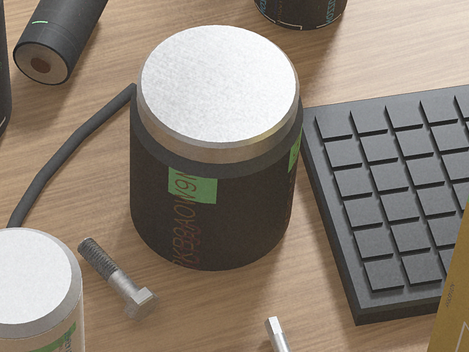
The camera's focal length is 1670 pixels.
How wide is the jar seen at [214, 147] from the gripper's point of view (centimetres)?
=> Somewhere near 8 cm.
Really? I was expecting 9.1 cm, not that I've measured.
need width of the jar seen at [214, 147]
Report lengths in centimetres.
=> I'd say 8 cm.
